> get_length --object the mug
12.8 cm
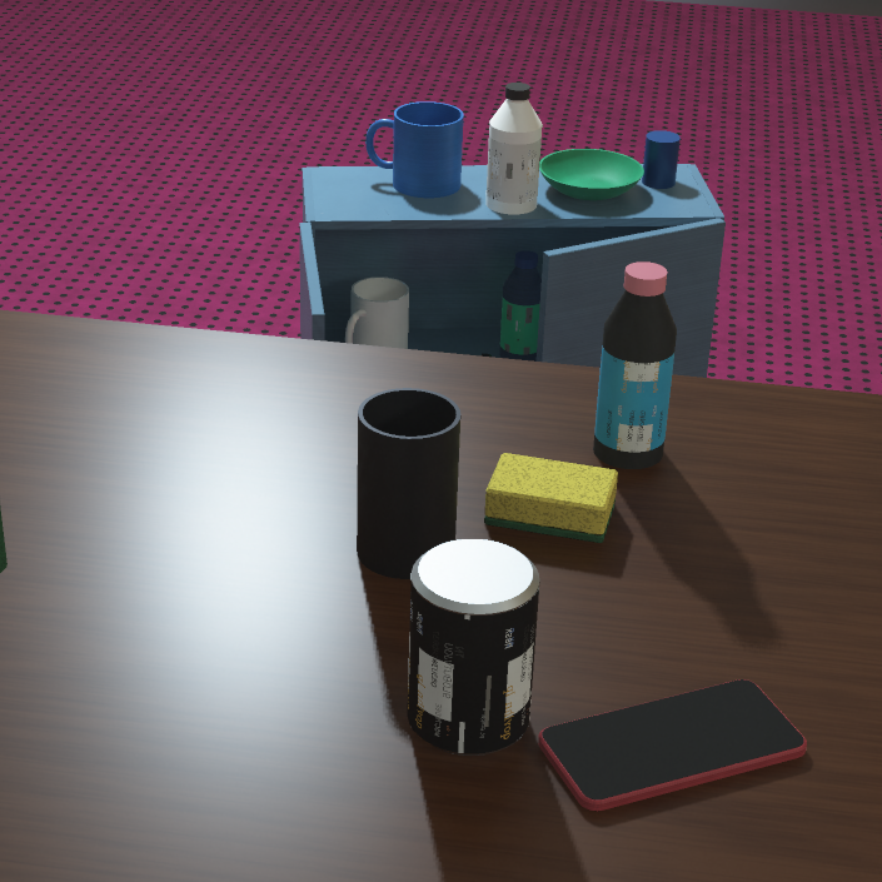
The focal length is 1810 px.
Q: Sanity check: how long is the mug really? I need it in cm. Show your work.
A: Physical size ~ 12.8 cm (your figure)
So the length is 12.8 cm.
